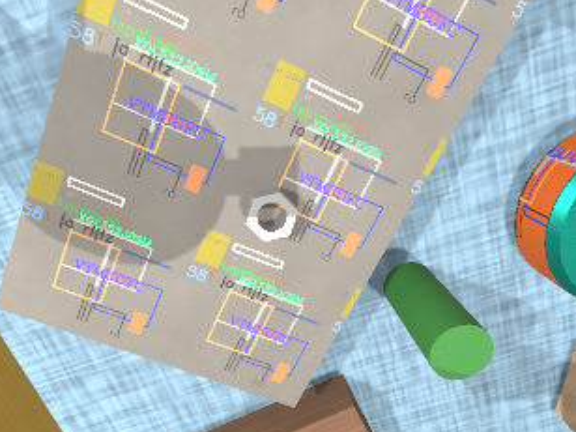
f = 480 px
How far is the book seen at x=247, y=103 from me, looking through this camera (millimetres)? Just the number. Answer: 198
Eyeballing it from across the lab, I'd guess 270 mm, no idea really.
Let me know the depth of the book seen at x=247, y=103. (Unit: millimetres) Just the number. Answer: 198
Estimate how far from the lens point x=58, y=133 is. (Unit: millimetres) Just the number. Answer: 193
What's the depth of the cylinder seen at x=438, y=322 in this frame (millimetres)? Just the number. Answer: 205
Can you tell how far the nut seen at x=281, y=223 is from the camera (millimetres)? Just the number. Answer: 210
